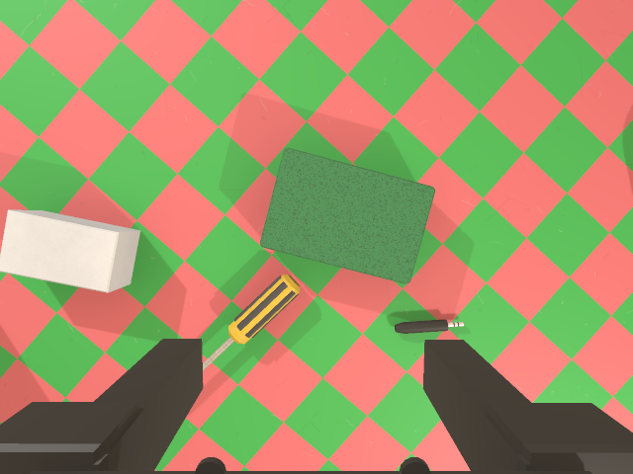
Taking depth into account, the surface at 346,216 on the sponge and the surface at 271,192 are 6.8 centimetres apart.
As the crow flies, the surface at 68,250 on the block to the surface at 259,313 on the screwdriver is 13.9 centimetres.
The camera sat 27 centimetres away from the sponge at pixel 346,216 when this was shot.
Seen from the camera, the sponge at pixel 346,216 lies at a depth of 27 centimetres.
